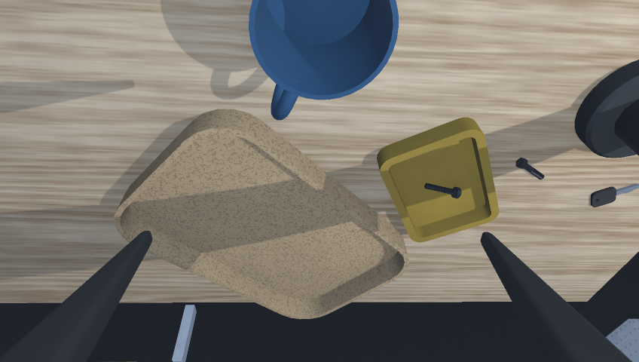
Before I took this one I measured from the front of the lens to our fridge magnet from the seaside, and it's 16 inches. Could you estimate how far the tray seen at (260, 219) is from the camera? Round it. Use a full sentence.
The tray seen at (260, 219) is at a depth of 16 inches.

